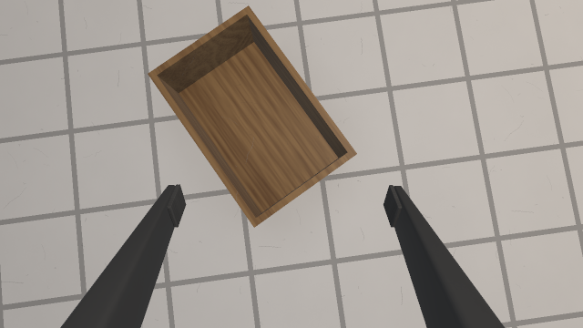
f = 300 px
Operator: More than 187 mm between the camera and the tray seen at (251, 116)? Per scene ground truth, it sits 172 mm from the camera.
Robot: No.
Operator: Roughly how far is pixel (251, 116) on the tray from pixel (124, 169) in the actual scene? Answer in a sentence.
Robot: I get 80 mm.
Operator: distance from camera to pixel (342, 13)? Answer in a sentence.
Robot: That's 179 mm.
